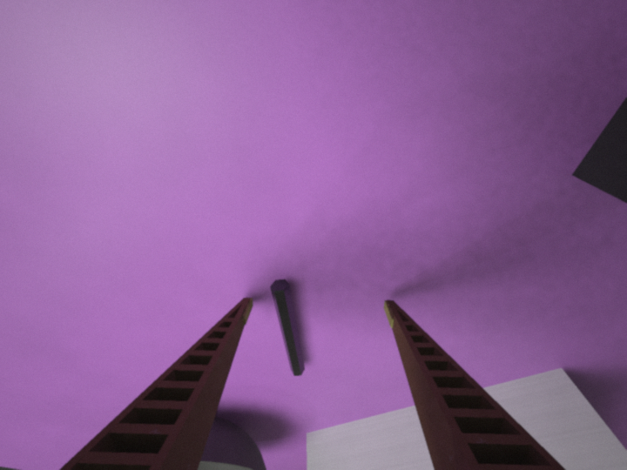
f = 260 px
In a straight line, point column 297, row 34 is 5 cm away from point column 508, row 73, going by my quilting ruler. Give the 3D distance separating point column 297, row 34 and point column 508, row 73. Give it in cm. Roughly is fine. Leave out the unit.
5
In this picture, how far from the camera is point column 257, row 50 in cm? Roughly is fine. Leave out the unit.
6
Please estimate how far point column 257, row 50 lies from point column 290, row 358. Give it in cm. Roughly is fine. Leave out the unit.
12
